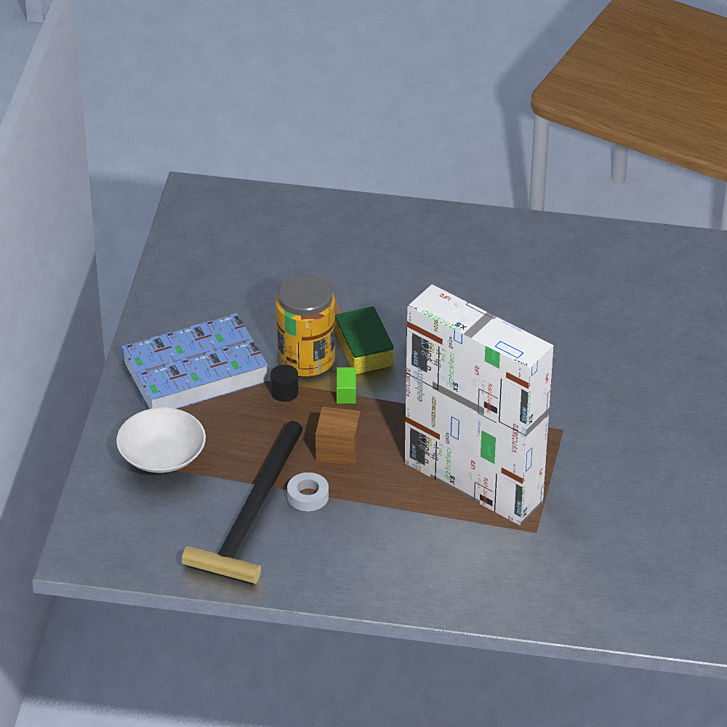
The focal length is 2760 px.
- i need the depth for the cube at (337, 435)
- 4.03 m
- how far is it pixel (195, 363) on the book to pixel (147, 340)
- 0.09 m
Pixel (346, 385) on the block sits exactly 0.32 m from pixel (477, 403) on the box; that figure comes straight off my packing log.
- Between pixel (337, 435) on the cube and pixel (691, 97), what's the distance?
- 1.29 m
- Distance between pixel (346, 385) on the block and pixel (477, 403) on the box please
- 0.32 m
